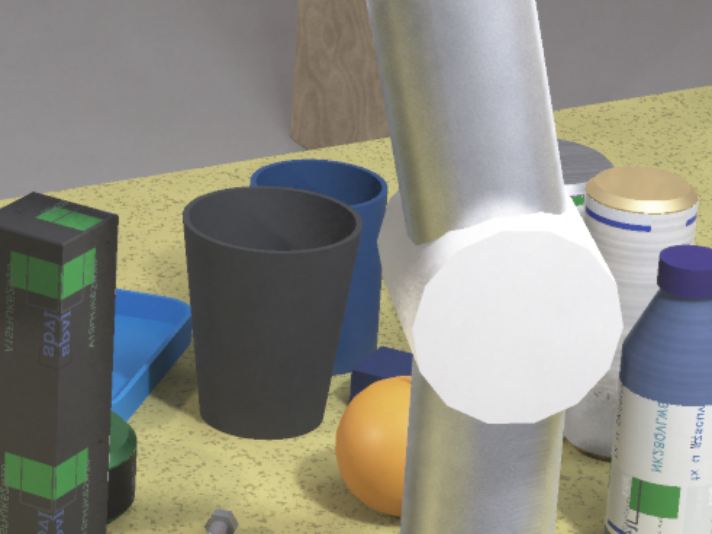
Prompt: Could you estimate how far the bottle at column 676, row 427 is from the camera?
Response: 1.72 metres.

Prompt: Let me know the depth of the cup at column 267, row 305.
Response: 1.82 metres.

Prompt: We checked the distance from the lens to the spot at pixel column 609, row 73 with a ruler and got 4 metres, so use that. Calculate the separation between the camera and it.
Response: 4 metres.

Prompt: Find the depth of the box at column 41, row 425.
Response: 1.46 metres.

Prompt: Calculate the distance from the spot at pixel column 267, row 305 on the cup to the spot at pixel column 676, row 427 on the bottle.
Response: 0.2 metres.

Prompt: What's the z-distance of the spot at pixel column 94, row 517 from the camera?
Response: 1.49 metres.

